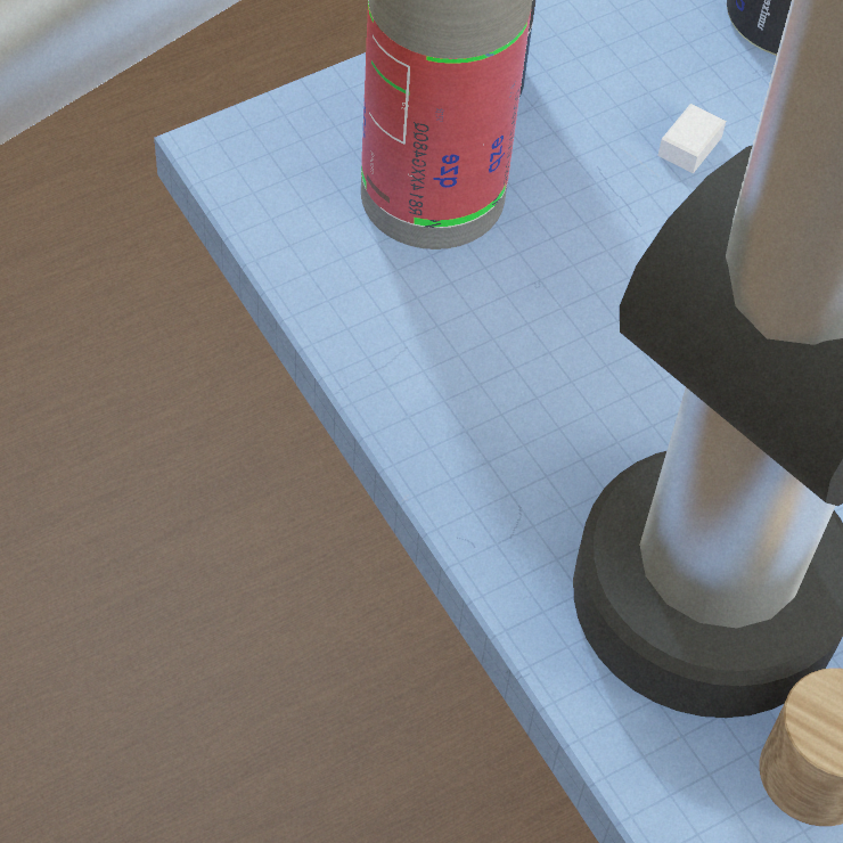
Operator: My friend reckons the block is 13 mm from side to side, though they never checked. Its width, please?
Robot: ~20 mm.
